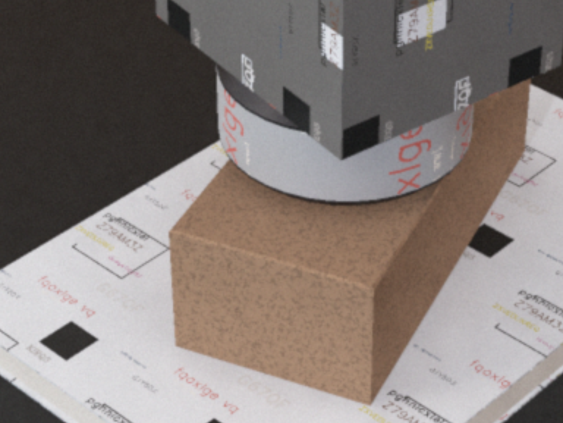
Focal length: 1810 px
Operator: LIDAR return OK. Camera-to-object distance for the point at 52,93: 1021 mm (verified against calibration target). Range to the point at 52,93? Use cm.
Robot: 102.1 centimeters
